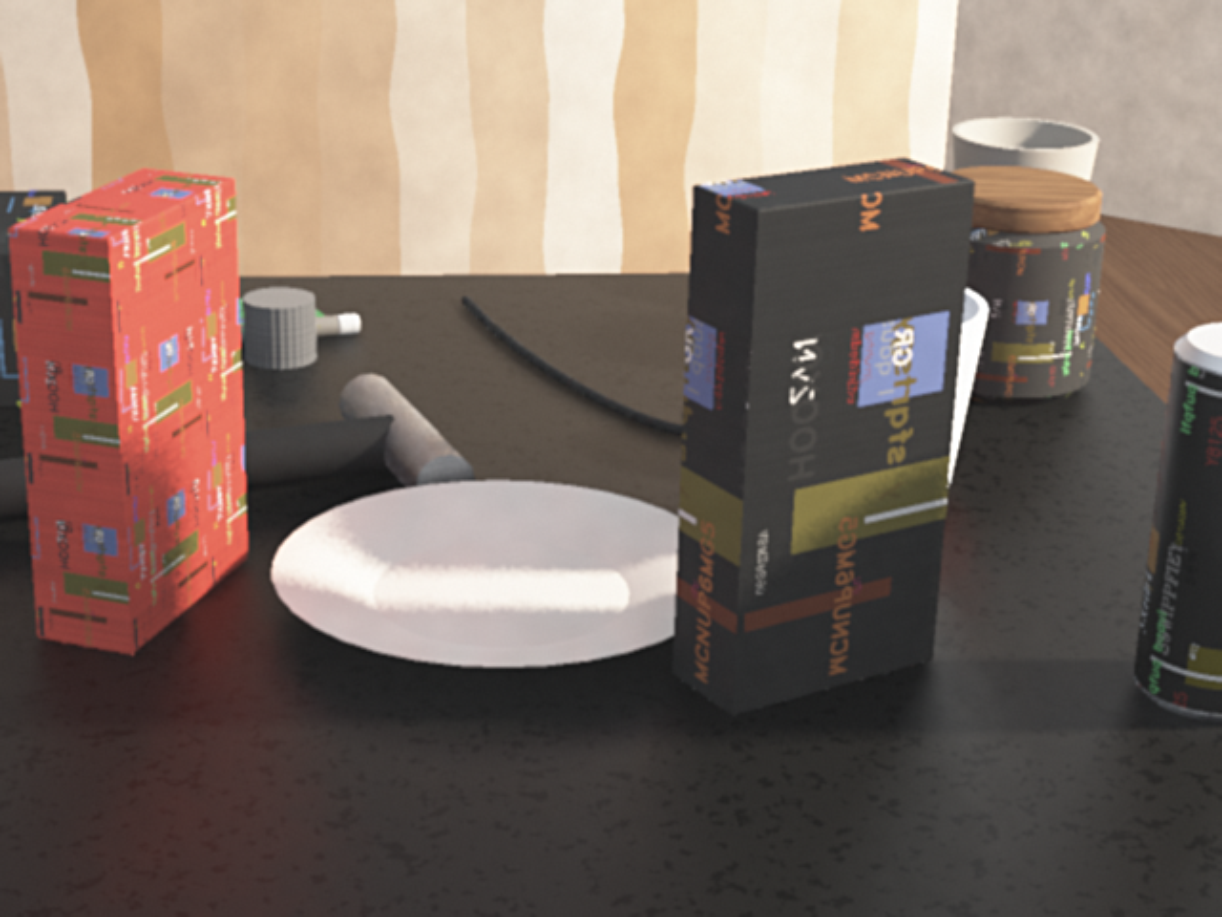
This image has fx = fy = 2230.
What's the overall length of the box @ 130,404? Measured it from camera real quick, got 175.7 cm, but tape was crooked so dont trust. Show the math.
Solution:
Depth ≈ 82.2 cm
Endpoints: (121, 179), (137, 649)
Span in pixels = √((137 - 121)² + (649 - 179)²) = 470 px
True span = depth × span in pixels / focal length = 82.2 × 470 / 2230 = 17.3 cm
